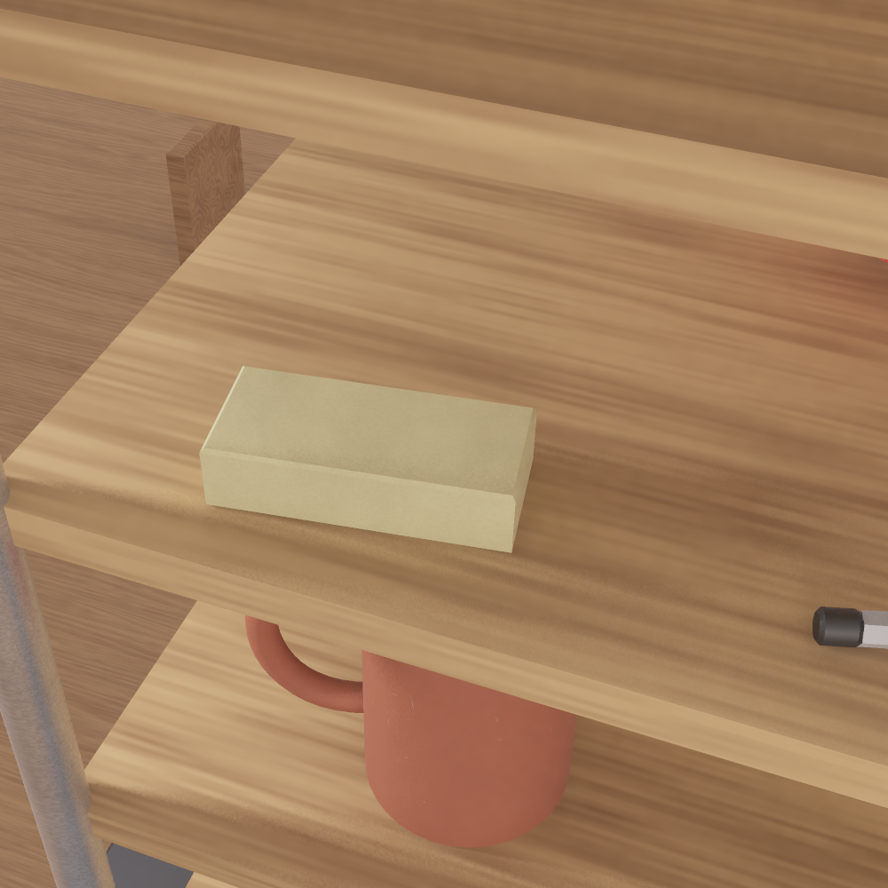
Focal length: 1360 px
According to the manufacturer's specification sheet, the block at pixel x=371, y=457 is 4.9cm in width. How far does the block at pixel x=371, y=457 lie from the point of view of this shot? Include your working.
Actual span ≈ 4.9 cm (your figure)
Endpoints: (354, 527), (377, 385)
Span in the image = √((377 − 354)² + (527 − 385)²) = 144 px
Depth = focal length × actual span / span in the image = 1360 × 4.9 / 144 = 46.3 cm
